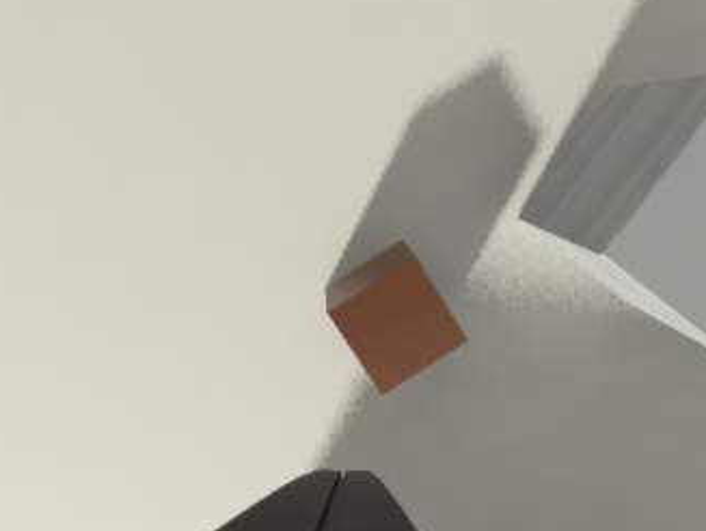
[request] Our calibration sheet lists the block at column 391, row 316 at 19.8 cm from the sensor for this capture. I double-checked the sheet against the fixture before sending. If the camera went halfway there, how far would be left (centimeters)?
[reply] Going by the figure you gave, it's 9.9 cm.
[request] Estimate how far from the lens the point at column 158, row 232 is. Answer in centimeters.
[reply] 22 cm from the camera.
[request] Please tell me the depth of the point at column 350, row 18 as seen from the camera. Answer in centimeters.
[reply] Depth: 20.9 cm.
